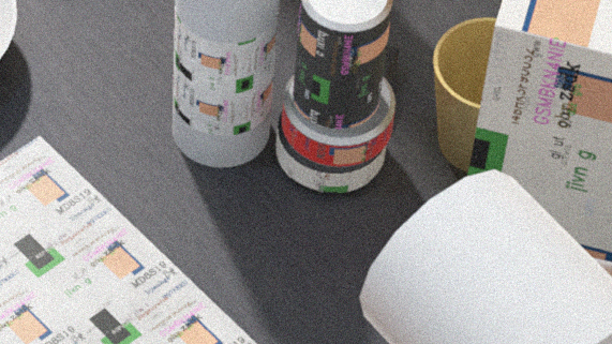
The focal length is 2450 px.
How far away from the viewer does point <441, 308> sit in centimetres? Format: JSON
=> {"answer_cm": 113.6}
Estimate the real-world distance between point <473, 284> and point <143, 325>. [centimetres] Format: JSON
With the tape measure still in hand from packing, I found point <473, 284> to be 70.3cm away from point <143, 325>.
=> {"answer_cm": 70.3}
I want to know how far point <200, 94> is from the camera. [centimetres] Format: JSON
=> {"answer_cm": 182.7}
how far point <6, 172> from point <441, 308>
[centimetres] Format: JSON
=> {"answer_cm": 80}
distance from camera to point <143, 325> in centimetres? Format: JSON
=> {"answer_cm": 180.3}
